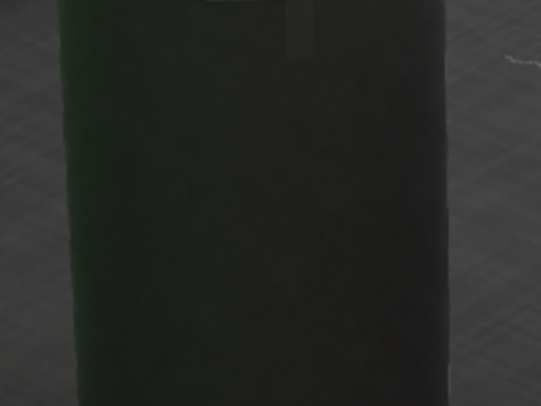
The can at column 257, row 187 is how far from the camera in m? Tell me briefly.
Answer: About 0.801 m.
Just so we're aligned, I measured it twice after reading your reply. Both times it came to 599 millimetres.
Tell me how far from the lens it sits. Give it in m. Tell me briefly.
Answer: 0.599 m.
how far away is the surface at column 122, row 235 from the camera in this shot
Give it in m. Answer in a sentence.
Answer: That's 0.61 m.
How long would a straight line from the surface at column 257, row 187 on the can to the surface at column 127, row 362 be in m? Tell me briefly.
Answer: Straight line: 0.034 m.
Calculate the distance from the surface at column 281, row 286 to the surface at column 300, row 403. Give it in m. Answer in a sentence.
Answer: I get 0.017 m.
